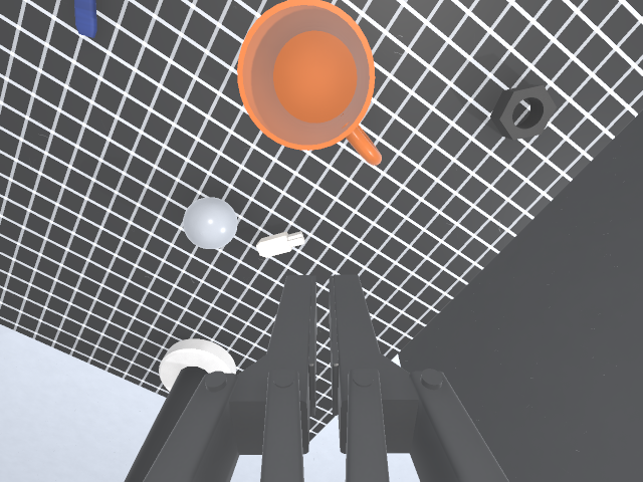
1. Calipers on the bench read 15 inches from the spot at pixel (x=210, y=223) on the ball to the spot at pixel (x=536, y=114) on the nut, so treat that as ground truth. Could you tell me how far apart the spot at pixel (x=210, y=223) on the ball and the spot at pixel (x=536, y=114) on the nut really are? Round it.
15 inches
